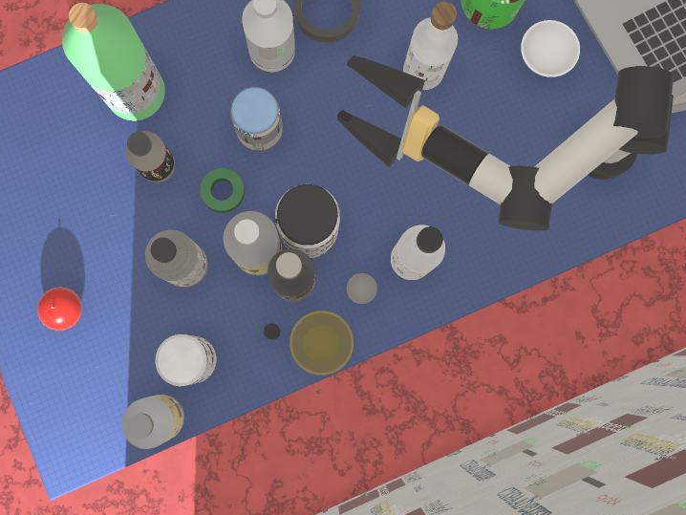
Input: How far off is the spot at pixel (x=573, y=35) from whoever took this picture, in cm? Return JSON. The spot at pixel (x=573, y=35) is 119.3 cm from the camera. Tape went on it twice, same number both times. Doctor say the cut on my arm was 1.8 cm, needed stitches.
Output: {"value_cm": 119.3}
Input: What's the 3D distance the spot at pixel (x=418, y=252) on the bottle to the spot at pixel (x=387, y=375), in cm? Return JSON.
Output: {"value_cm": 84}
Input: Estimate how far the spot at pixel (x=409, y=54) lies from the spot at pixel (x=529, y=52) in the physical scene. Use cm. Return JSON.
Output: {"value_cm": 17.9}
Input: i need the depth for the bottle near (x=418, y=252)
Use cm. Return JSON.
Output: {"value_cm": 101.2}
